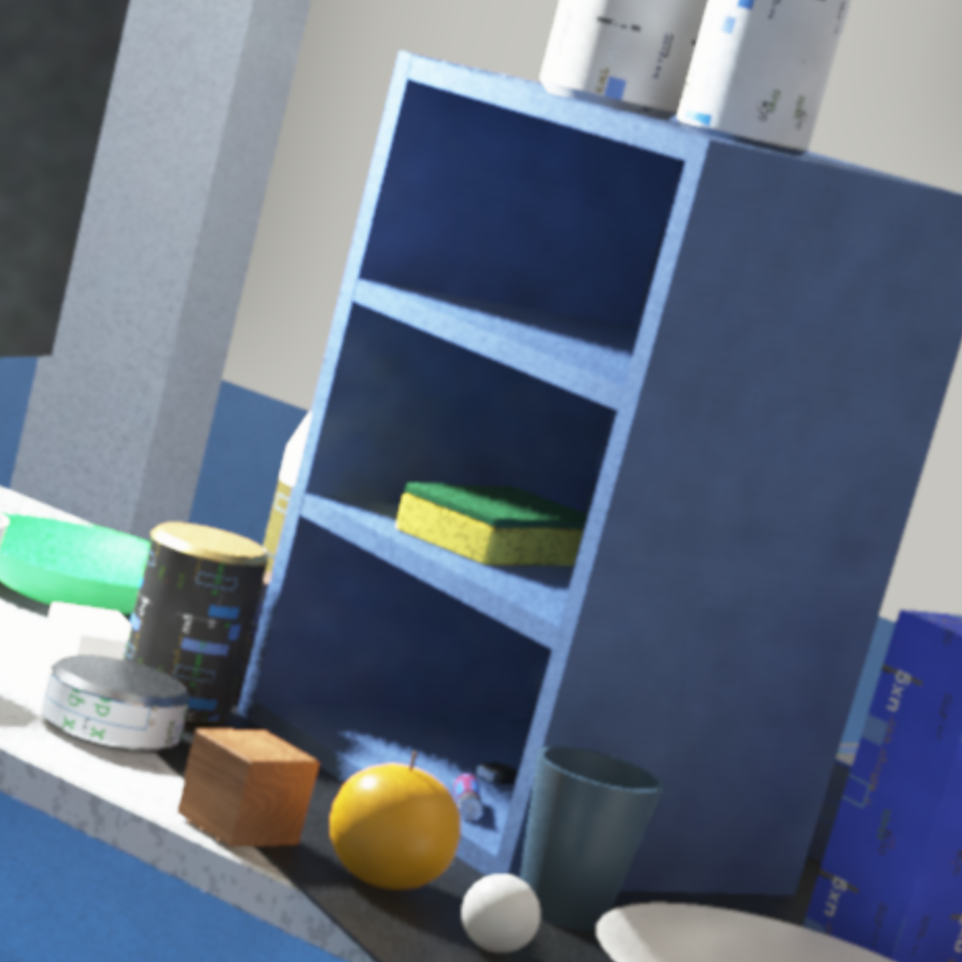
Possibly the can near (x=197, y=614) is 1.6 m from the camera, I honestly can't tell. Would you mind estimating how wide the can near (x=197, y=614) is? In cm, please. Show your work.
Distance ≈ 178.2 cm
Edge pixels: (134, 610), (249, 638)
Size in the image = √((249 − 134)² + (638 − 610)²) = 118 px
Focal length ≈ 2920 px
Physical size = distance × size in the image / focal length = 178.2 × 118 / 2920 = 7.2 cm
